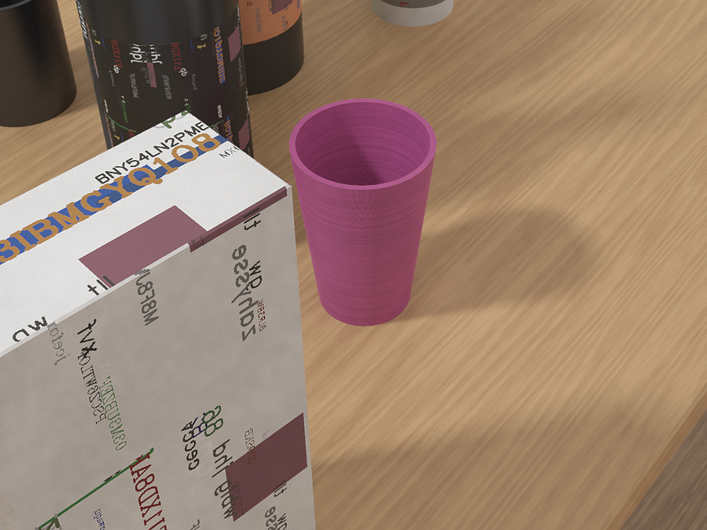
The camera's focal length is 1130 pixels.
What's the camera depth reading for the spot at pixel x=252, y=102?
approximately 751 mm
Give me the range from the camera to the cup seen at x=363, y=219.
approximately 539 mm
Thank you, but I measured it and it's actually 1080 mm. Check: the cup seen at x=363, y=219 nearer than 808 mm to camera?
no
